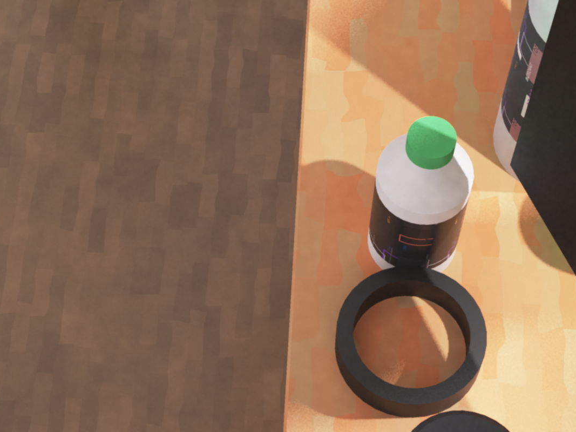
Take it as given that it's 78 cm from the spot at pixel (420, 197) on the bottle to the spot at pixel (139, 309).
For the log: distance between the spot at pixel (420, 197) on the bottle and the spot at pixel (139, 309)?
I get 78 cm.
